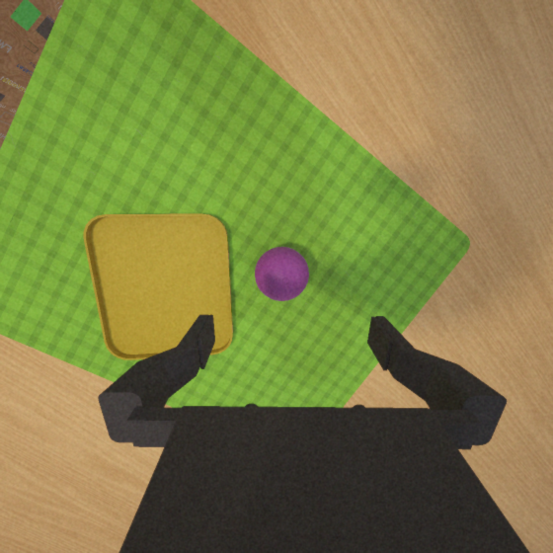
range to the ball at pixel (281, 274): 0.231 metres
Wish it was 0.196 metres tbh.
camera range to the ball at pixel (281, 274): 0.231 metres
